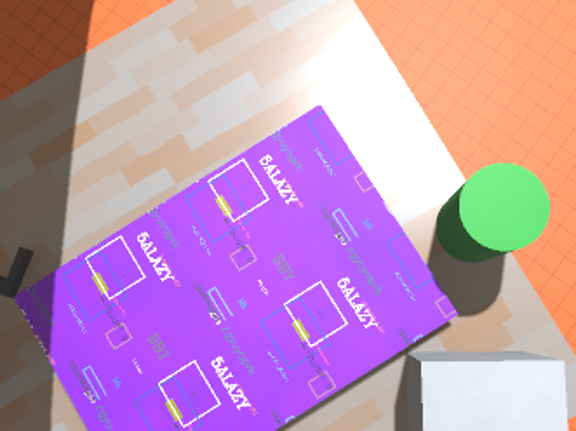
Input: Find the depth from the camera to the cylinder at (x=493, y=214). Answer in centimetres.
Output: roughly 24.8 centimetres
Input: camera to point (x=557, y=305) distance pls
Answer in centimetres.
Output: roughly 29.9 centimetres
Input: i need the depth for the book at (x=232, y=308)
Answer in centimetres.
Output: roughly 29.9 centimetres
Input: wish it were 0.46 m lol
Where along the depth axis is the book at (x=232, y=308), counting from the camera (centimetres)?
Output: roughly 29.9 centimetres
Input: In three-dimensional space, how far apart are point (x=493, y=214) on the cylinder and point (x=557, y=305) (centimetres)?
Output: roughly 8.5 centimetres
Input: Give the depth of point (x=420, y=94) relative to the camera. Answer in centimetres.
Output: roughly 32.2 centimetres
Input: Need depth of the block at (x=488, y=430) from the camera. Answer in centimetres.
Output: roughly 24 centimetres
